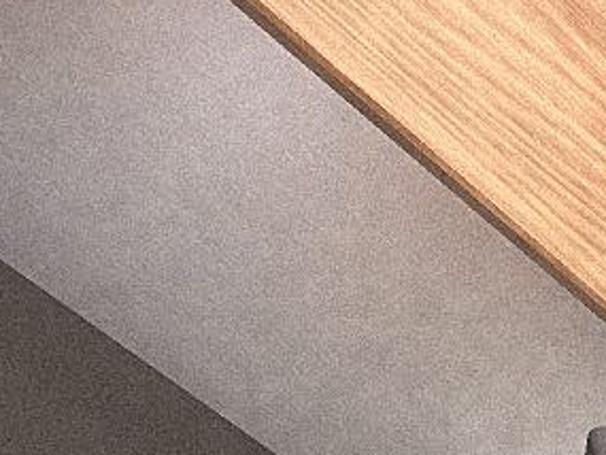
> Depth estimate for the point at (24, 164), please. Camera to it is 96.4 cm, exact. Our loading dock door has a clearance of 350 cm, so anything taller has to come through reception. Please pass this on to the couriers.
No need to estimate: it's 96.4 cm.
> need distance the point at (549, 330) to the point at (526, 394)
It comes to 8.1 cm.
